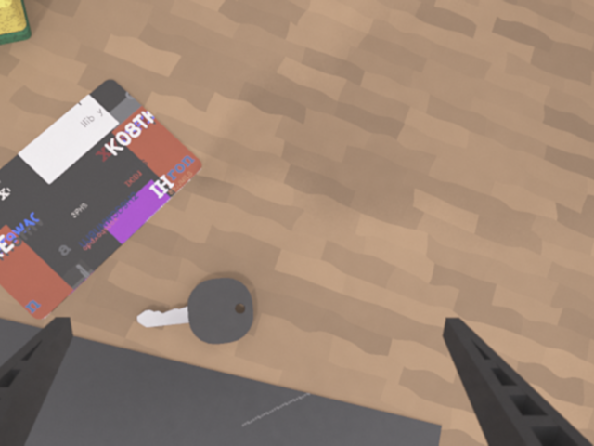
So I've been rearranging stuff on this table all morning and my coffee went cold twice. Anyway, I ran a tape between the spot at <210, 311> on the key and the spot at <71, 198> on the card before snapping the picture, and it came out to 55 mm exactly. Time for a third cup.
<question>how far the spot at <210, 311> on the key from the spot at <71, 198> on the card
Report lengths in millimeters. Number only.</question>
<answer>55</answer>
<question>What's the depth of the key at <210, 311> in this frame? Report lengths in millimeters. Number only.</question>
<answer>159</answer>
